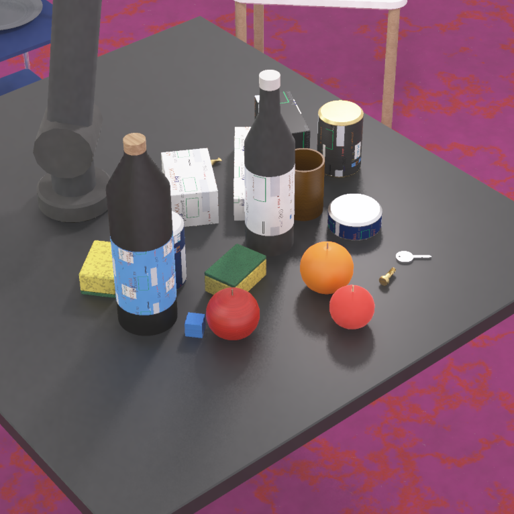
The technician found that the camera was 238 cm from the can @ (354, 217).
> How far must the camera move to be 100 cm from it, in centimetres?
138
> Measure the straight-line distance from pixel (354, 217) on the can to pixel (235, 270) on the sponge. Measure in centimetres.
27
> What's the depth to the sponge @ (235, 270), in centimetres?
227
